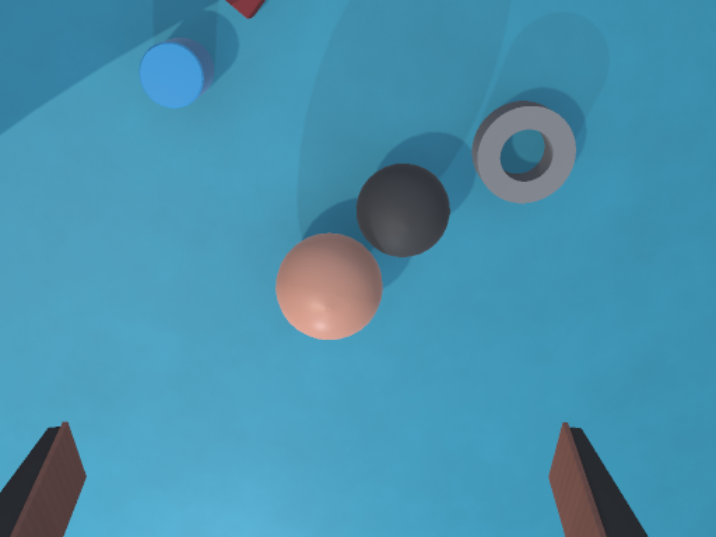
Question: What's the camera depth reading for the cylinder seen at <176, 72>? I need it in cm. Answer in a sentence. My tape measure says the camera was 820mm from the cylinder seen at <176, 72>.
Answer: The camera depth at the cylinder seen at <176, 72> is 82 cm.

